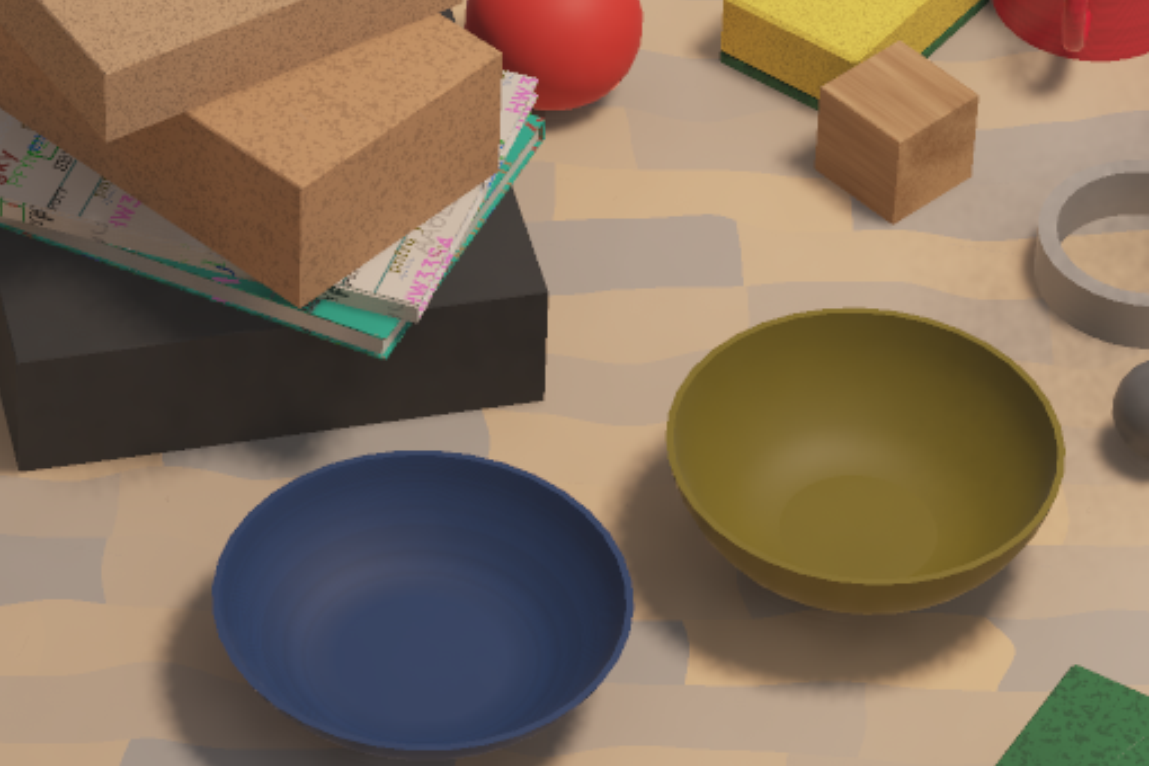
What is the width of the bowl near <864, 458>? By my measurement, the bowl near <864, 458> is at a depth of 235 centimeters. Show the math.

Distance from the camera ≈ 235.0 cm (given)
Opposite edges: (670, 461), (1064, 461)
Size in the image = 1064 - 670 = 394 px
Focal length ≈ 6720 px
Real size = distance from the camera · size in the image / focal length = 235.0 · 394 / 6720 = 13.8 cm
